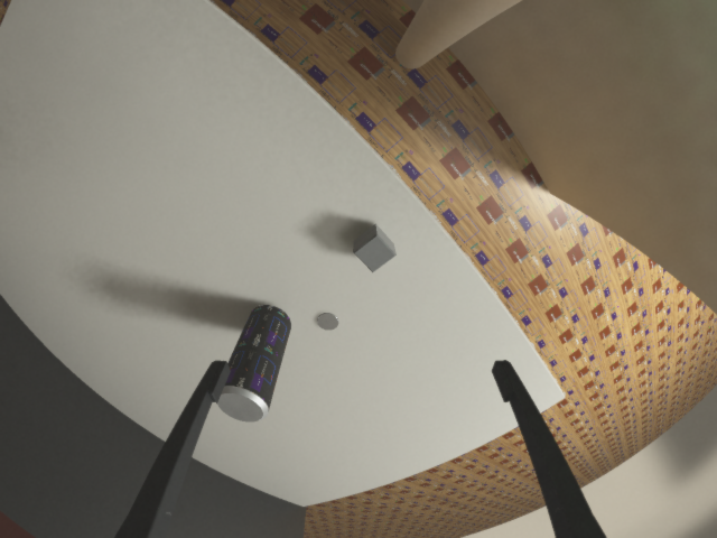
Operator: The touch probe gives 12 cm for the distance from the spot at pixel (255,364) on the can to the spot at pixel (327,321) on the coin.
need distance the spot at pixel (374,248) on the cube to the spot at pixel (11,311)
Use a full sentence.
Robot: The Euclidean distance from the spot at pixel (374,248) on the cube to the spot at pixel (11,311) measures 87.5 cm.
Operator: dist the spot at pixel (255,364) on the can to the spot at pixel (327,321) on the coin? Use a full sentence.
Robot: Measured point to point, the spot at pixel (255,364) on the can and the spot at pixel (327,321) on the coin are 12 cm apart.
